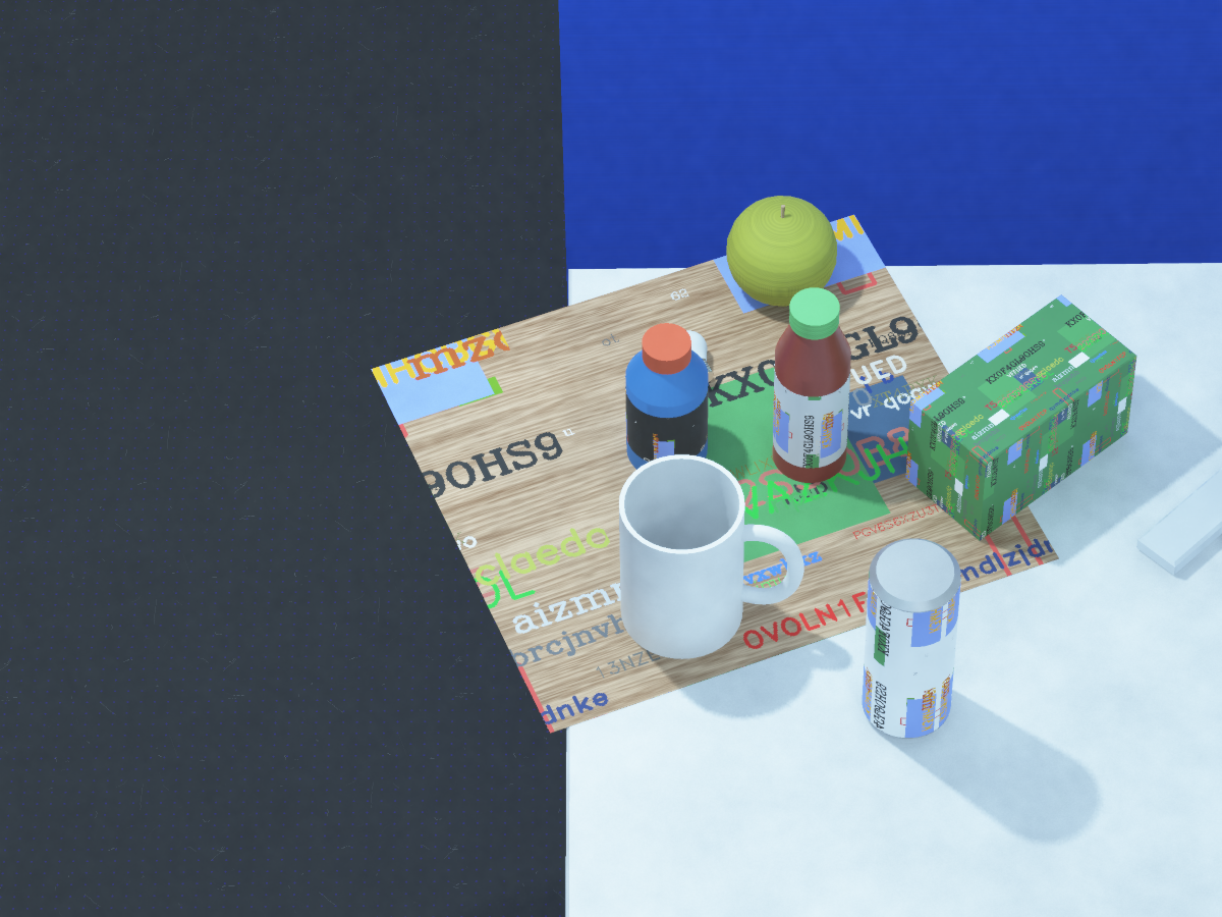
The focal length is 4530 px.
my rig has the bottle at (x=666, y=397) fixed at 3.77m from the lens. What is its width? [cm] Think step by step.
Depth: about 377.0 cm (from the question)
Edge pixels: (625, 396), (707, 396)
Span in pixels = 707 - 625 = 82 px
Physical span = depth * span in pixels / focal length = 377.0 * 82 / 4530 = 6.8 cm
